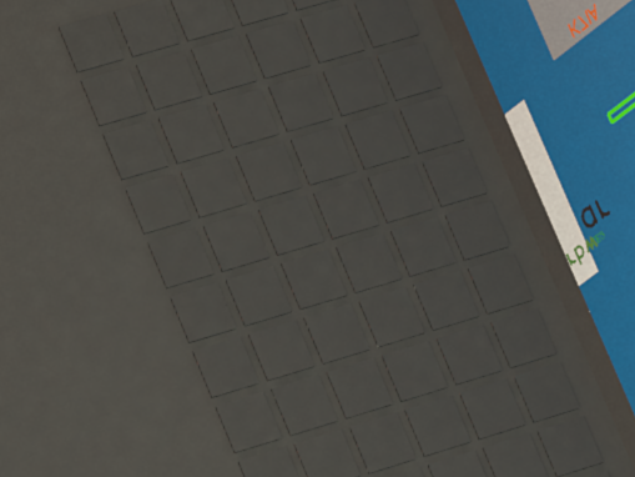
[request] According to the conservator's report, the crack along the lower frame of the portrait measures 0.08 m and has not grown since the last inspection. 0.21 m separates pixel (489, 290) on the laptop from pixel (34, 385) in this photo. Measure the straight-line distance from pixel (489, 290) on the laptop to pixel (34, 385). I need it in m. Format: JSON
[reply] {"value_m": 0.21}
